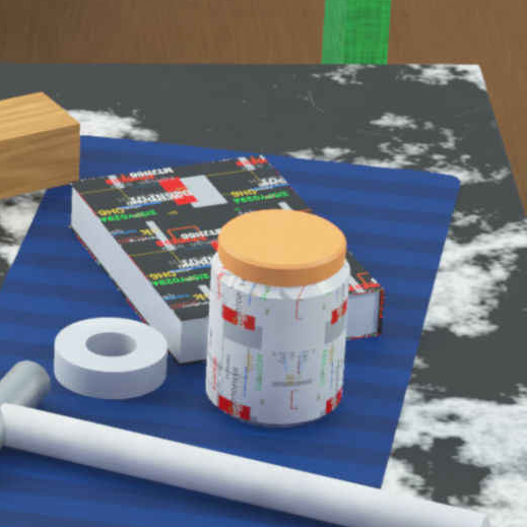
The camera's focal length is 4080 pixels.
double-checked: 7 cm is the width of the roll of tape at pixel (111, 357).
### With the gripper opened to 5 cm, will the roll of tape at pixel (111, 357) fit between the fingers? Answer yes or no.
No

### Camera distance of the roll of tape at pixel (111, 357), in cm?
258

